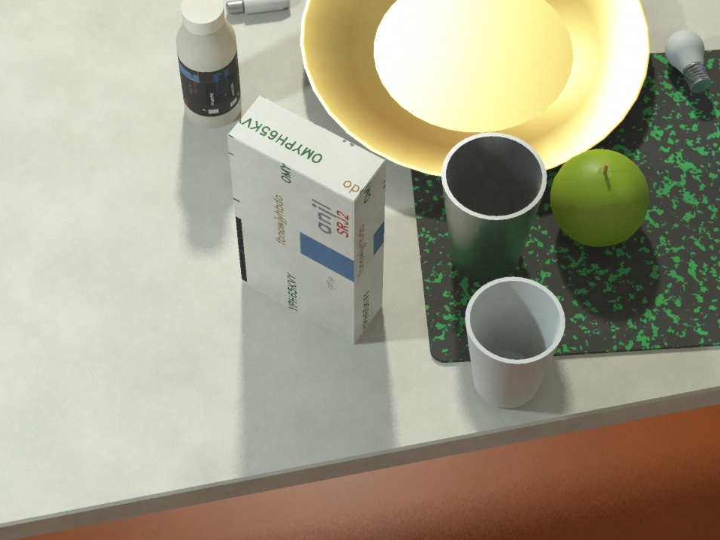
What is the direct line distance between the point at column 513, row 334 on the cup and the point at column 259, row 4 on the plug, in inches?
13.9 inches
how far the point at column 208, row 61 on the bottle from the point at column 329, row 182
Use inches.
8.6 inches
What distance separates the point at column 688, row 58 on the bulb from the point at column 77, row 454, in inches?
21.2 inches
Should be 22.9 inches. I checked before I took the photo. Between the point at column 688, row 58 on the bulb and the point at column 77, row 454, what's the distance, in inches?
22.9 inches
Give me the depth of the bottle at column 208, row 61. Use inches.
55.8 inches
